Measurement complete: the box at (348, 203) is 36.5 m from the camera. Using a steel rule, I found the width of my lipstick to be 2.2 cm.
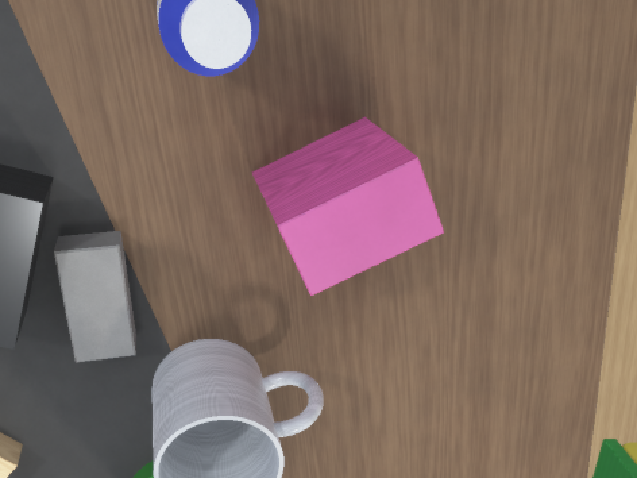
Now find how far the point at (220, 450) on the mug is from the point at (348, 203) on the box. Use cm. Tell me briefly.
Around 23.1 cm, point to point.
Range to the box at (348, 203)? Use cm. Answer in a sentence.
Roughly 36.5 cm. The 36.5 m figure must have the wrong number or unit.
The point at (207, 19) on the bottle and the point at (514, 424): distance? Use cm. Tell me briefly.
I'd say 43.3 cm.
